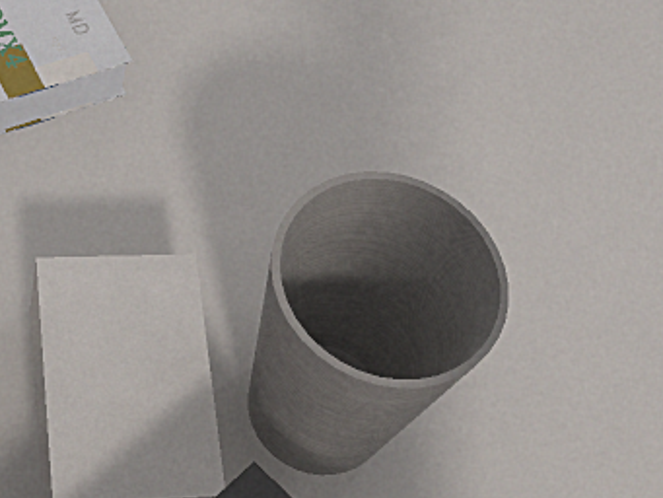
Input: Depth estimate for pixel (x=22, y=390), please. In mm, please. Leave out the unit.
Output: 571
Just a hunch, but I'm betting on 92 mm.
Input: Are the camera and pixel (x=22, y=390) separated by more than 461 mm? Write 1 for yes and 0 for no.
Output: 1
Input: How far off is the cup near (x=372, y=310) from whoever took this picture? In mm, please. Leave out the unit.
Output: 583
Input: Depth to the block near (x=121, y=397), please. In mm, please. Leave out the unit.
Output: 532
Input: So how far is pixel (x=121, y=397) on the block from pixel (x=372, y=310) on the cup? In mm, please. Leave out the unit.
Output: 111
